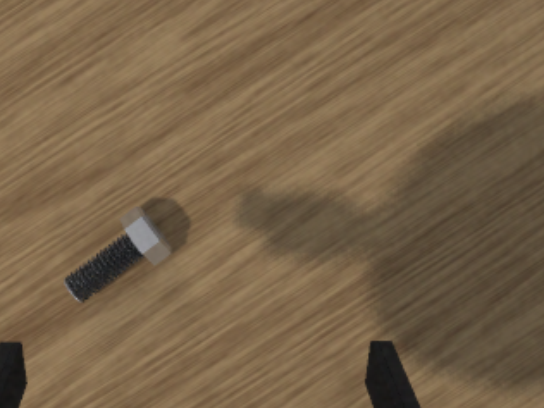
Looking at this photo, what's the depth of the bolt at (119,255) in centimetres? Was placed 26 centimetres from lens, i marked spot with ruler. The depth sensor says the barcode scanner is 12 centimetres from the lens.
26
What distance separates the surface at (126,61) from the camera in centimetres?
28.1
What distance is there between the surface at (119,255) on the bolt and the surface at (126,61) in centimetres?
8.2
